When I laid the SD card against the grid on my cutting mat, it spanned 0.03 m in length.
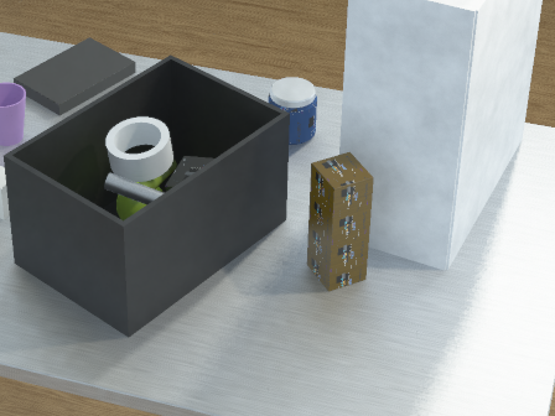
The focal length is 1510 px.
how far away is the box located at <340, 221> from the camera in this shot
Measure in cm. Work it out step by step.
True span ≈ 22.3 cm
Endpoints: (335, 289), (343, 153)
Span in the image = √((343 - 335)² + (289 - 153)²) = 136 px
Distance from the camera = focal length × true span / span in the image = 1510 × 22.3 / 136 = 247.6 cm
